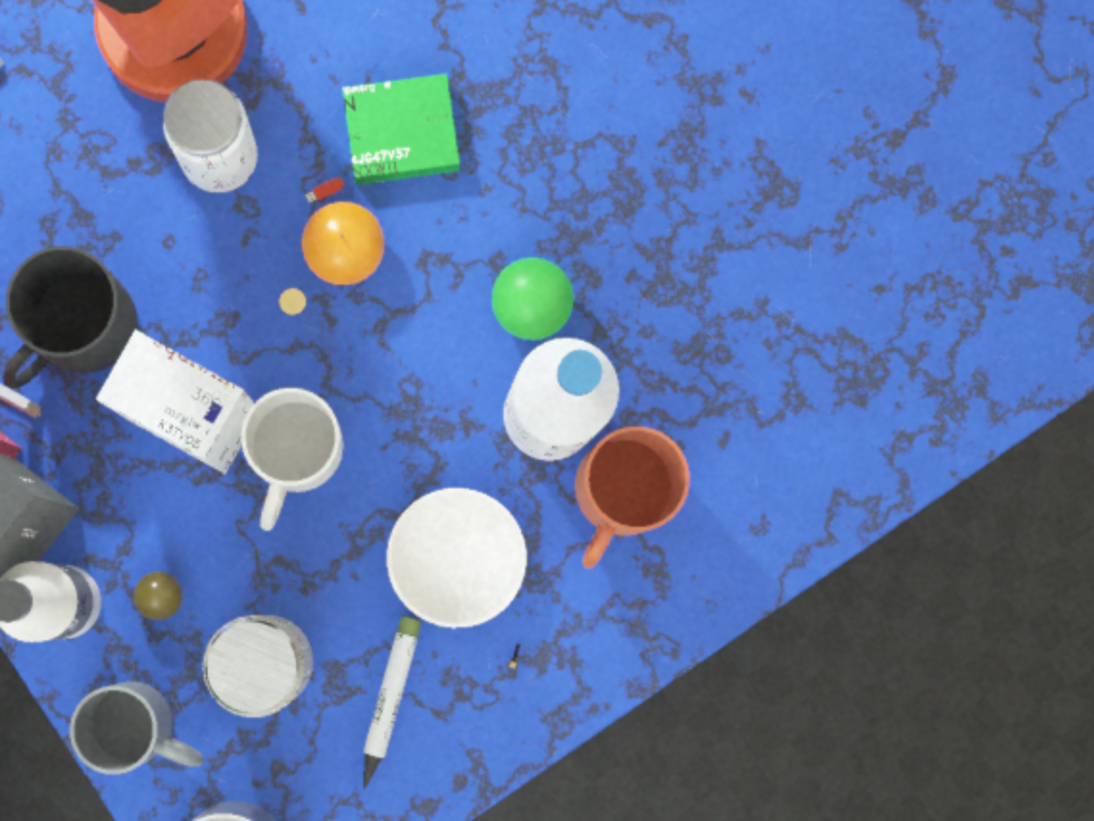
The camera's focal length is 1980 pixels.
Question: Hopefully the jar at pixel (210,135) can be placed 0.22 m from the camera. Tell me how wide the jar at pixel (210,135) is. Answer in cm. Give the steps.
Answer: Distance ≈ 151.9 cm
Edges: (174, 153), (246, 117)
Size in the image = √((246 − 174)² + (153 − 117)²) = 80 px
Physical size = distance × size in the image / focal length = 151.9 × 80 / 1980 = 6.1 cm
